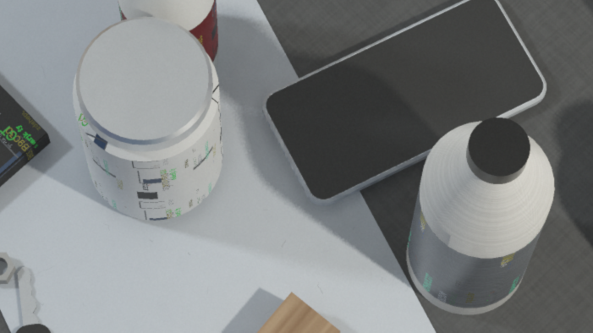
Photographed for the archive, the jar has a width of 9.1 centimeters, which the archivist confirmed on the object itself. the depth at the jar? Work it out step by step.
Real span ≈ 9.1 cm (as stated)
Edges: (78, 122), (220, 114)
Span in pixels = √((220 - 78)² + (122 - 114)²) = 142 px
Focal length ≈ 2250 px
Depth = focal length · real span / span in pixels = 2250 · 9.1 / 142 = 144.2 cm
